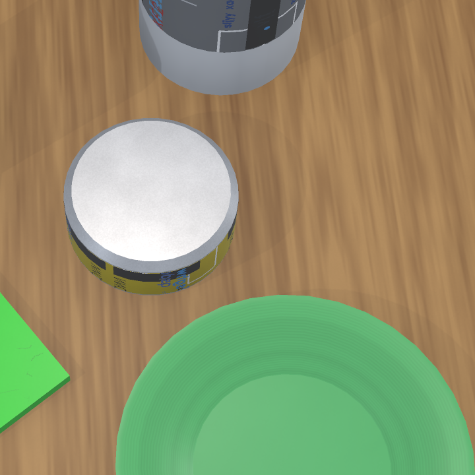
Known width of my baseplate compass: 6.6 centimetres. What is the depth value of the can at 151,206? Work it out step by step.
Physical size ≈ 8.3 cm
Opposite edges: (64, 206), (237, 206)
Size in pixels = 237 - 64 = 173 px
Focal length ≈ 1270 px
Depth = focal length × physical size / size in pixels = 1270 × 8.3 / 173 = 60.9 cm
